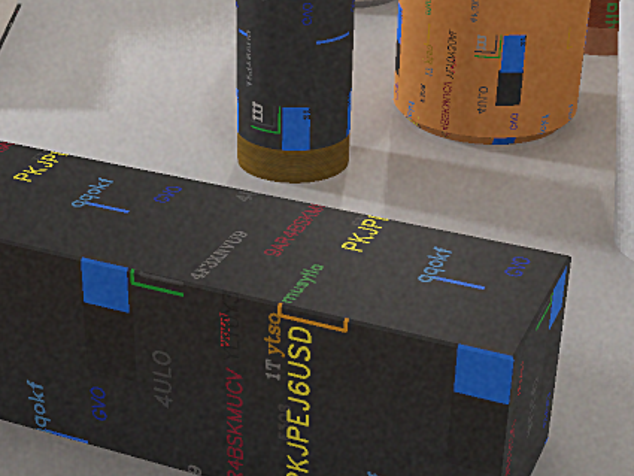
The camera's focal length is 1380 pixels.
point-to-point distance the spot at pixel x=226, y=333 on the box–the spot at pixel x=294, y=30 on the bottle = 8.3 in.
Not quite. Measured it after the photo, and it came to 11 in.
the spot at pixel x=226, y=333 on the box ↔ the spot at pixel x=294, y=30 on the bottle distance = 11 in.
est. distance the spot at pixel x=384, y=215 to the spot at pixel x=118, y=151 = 6.8 in.
